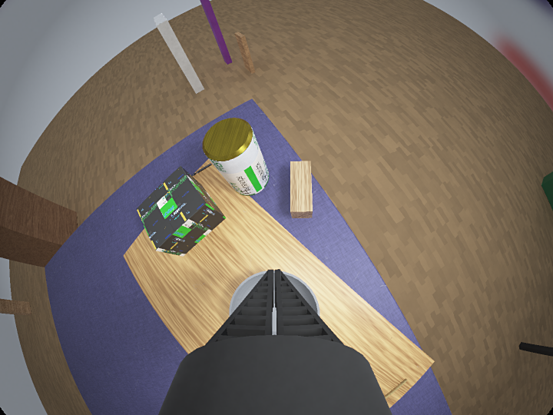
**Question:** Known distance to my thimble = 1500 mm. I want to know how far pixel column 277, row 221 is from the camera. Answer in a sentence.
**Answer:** The distance from the camera to pixel column 277, row 221 is 326 mm.

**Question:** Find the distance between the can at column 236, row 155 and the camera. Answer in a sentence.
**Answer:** The can at column 236, row 155 sits 233 mm from the camera.

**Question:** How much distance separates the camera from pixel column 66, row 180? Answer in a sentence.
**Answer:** Pixel column 66, row 180 is at a depth of 1467 mm.

